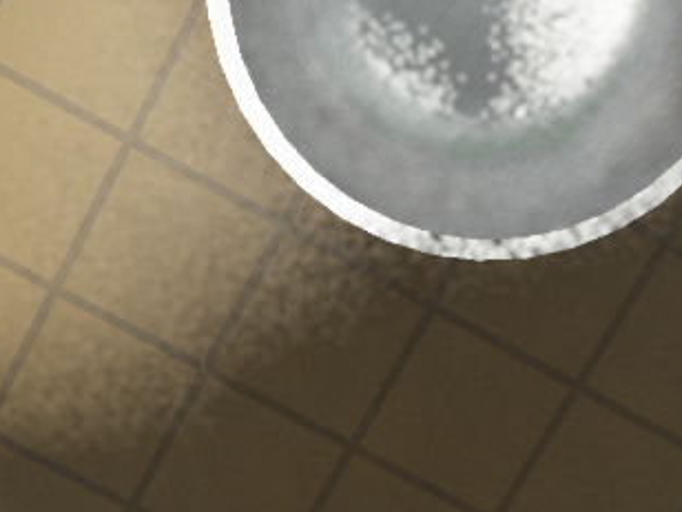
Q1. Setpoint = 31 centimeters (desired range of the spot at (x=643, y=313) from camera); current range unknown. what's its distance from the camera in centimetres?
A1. 17.1 centimeters

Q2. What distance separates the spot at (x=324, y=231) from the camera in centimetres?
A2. 17.3 centimeters

